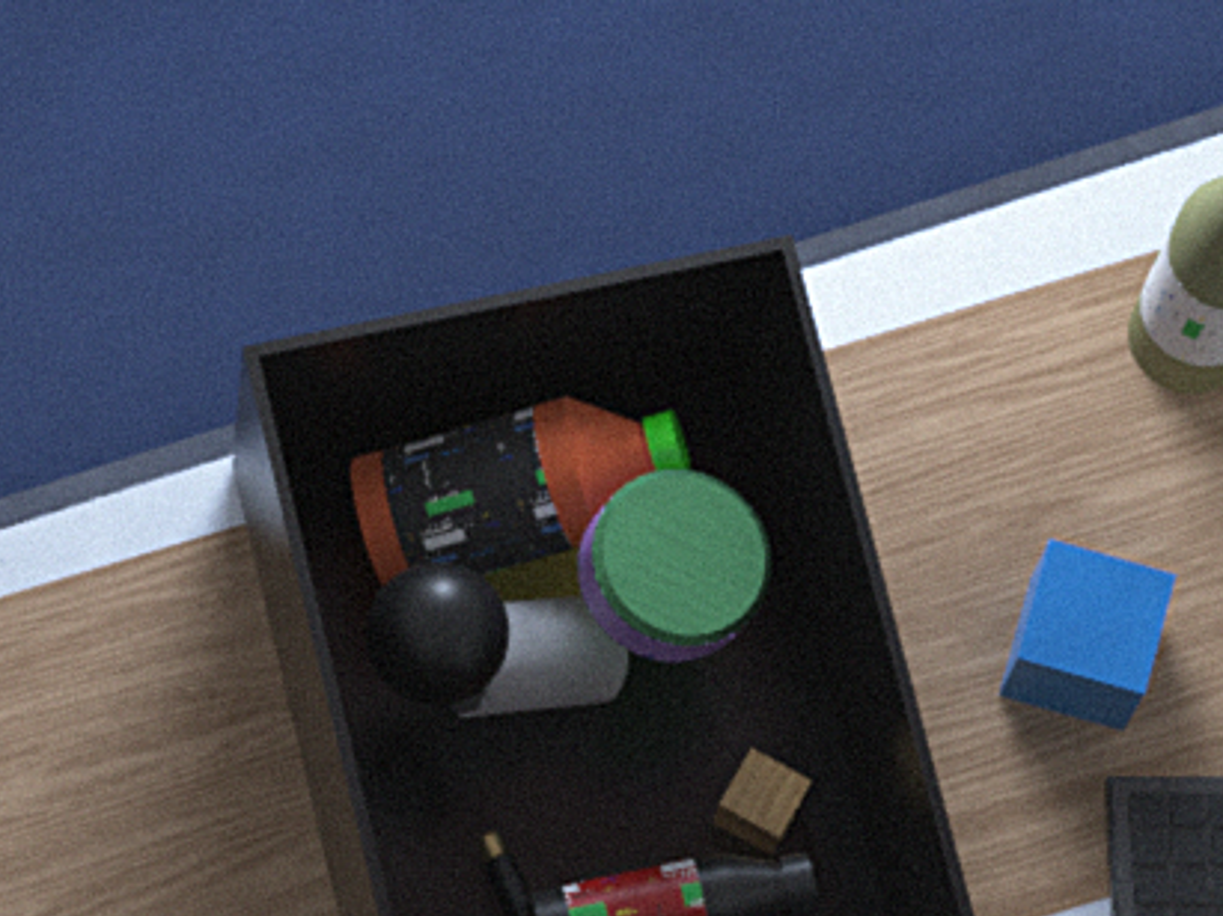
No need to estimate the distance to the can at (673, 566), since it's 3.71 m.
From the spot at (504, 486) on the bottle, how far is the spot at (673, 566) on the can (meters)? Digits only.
0.12
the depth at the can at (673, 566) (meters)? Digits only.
3.71
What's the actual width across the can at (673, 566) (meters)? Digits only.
0.11
